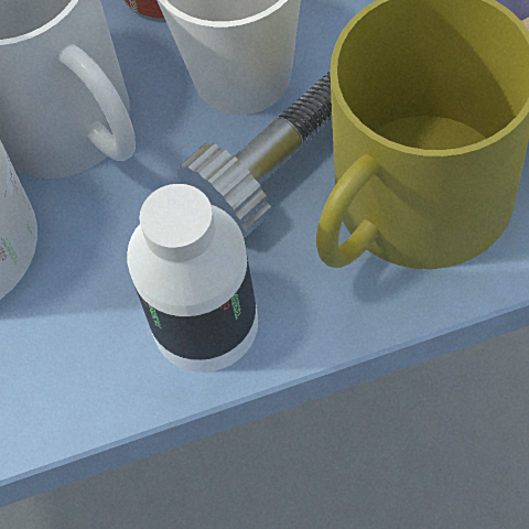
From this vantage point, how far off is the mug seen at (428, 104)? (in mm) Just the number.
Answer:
634
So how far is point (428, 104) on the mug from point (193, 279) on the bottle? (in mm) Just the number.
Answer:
183
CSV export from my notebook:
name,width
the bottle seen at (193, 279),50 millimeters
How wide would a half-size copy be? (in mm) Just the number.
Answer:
25
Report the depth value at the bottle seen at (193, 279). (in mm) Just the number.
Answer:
523
